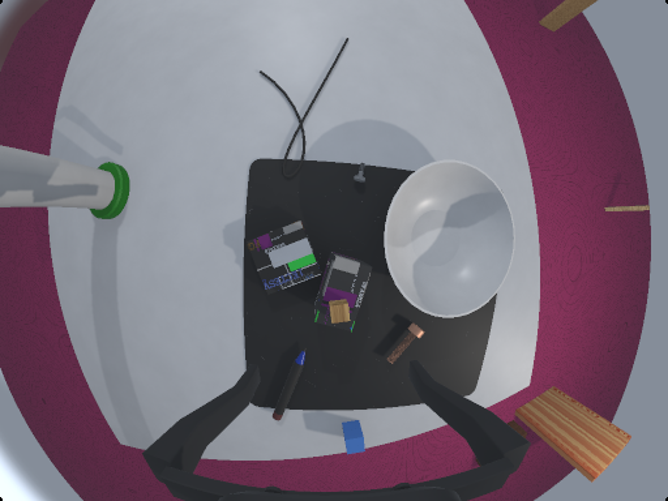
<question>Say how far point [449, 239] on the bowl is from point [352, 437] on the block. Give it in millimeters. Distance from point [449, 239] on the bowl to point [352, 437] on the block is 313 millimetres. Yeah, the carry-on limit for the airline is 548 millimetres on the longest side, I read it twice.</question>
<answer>The segment joining point [449, 239] on the bowl and point [352, 437] on the block has a length of 313 millimetres.</answer>
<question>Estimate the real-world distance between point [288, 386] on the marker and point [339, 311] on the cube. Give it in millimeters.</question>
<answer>Going straight from point [288, 386] on the marker to point [339, 311] on the cube covers 159 millimetres.</answer>
